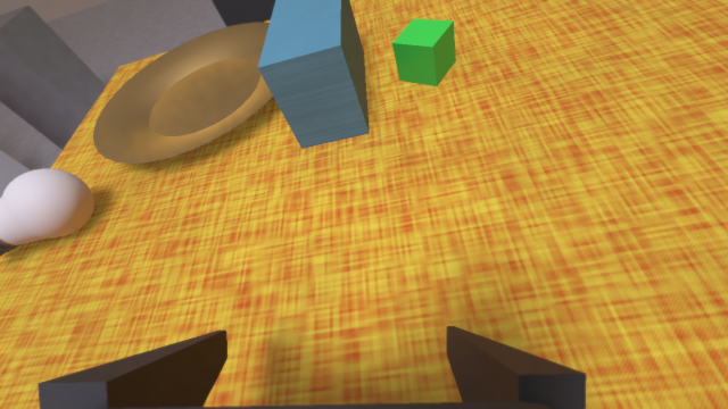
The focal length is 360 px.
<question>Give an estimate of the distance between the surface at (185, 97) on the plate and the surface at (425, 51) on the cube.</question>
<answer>Roughly 21 centimeters</answer>
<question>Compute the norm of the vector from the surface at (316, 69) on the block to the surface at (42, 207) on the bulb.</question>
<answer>Roughly 18 centimeters</answer>
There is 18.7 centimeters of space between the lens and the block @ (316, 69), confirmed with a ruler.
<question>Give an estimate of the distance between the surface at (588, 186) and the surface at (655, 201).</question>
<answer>Roughly 2.5 centimeters</answer>
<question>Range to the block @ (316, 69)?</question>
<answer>18.7 centimeters</answer>
